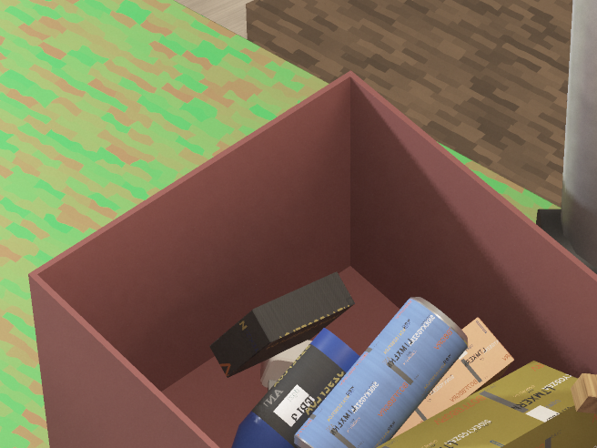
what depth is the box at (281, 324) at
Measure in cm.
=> 226
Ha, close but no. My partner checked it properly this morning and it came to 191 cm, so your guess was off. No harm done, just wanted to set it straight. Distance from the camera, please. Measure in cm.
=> 191
